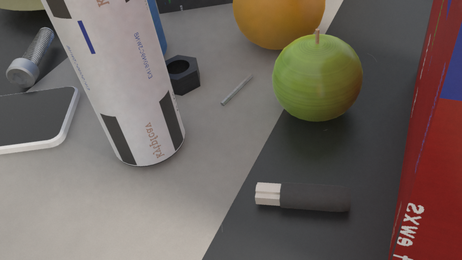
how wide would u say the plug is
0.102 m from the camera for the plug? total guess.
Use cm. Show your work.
Depth: about 23.8 cm
Edge pixels: (302, 209), (303, 183)
Size in pixels = sqrt((303 - 302)^2 + (209 - 183)^2) = 26 px
Focal length: about 400 px
Actual size = depth * size in pixels / focal length = 23.8 * 26 / 400 = 1.5 cm
